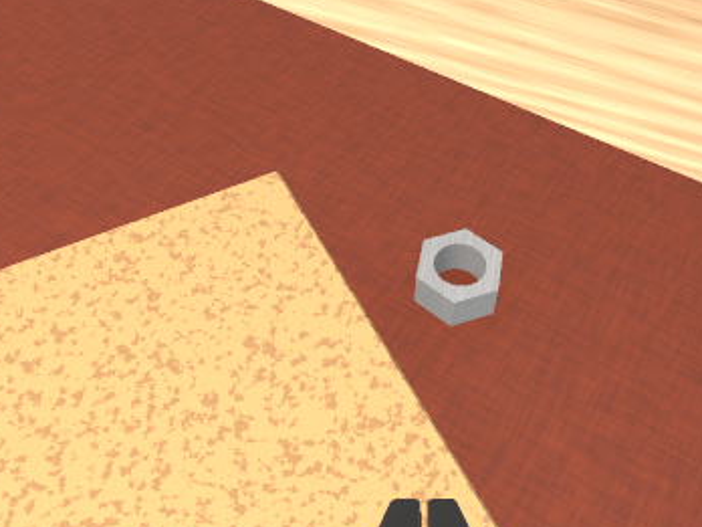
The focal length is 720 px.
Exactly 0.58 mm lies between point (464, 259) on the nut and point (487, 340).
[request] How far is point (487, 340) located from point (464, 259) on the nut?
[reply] I think there's been a mix-up: it looks like 28 mm, not 0.58 mm.
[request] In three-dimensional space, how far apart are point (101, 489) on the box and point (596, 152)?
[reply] 208 mm
